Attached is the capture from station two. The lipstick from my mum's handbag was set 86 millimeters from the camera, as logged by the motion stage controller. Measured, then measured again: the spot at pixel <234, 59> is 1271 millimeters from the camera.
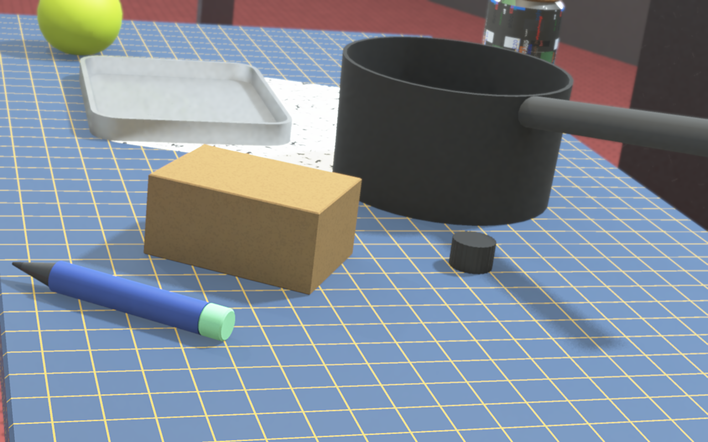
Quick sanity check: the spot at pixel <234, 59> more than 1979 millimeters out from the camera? No.
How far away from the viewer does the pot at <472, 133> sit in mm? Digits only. 869
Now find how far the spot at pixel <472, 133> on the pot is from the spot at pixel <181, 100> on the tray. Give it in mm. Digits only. 325
